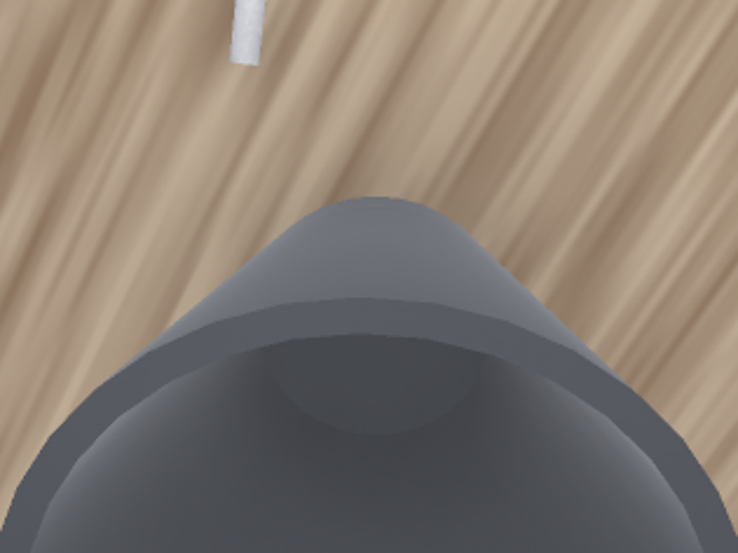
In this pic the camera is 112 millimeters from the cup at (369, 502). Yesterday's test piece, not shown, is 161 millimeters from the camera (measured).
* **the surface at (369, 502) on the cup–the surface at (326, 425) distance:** 16 millimeters
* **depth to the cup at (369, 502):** 112 millimeters
